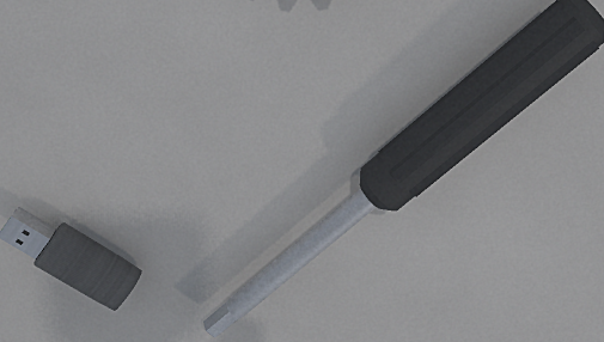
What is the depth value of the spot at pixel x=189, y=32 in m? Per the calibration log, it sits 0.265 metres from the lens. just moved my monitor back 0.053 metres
0.265 metres
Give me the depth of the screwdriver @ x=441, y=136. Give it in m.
0.257 metres
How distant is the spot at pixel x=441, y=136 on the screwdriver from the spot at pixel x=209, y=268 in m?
0.108 metres
